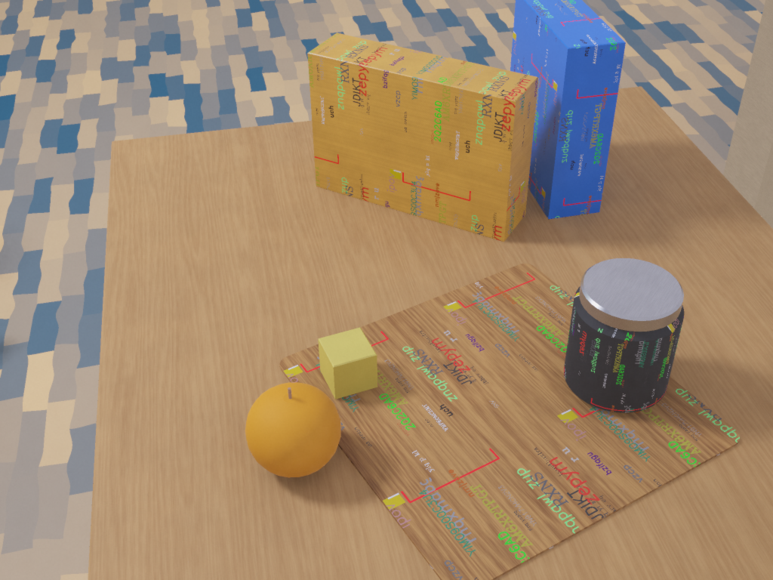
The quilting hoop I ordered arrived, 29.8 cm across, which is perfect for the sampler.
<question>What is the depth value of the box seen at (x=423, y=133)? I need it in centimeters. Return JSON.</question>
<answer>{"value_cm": 98}</answer>
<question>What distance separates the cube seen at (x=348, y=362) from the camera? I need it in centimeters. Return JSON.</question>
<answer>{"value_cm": 80.1}</answer>
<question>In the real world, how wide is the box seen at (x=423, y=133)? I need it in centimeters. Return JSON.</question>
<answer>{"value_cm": 24.4}</answer>
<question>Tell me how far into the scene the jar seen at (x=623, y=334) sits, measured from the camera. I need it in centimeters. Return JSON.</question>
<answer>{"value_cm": 75}</answer>
